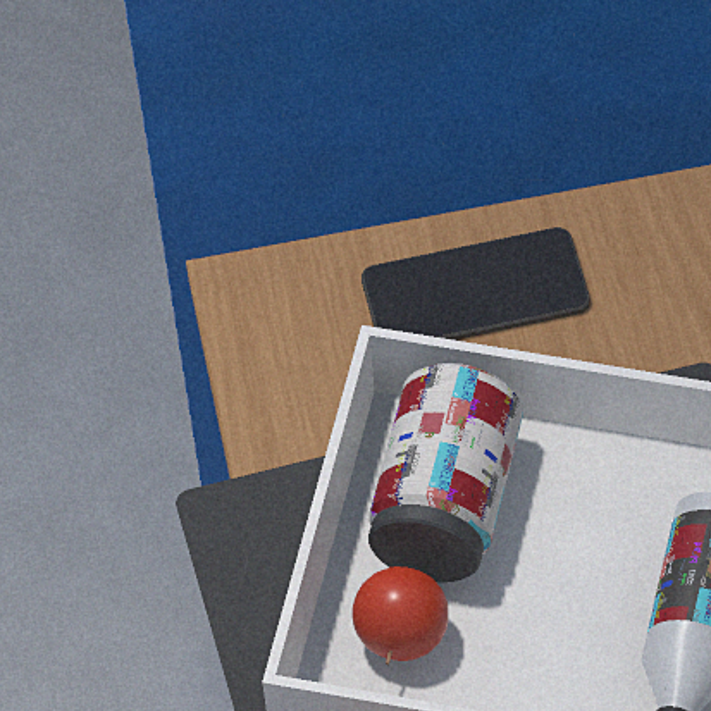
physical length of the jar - 0.15 m
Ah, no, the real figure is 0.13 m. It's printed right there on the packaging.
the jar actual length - 0.13 m
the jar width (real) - 0.07 m
